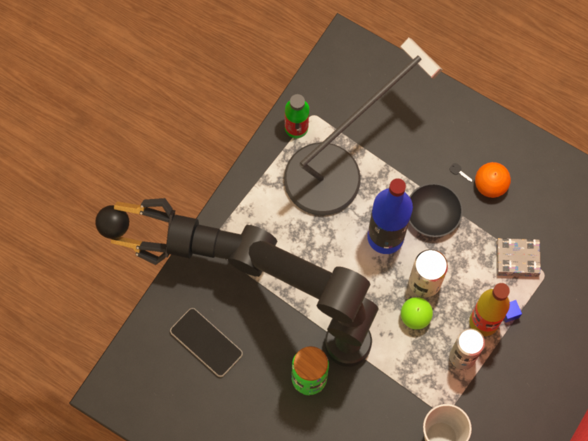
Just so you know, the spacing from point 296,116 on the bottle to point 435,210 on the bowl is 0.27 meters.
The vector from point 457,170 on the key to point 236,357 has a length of 0.47 meters.
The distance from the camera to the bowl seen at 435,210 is 2.21 meters.
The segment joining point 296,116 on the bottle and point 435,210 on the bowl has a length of 0.27 meters.
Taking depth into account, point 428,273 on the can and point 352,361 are 0.18 meters apart.
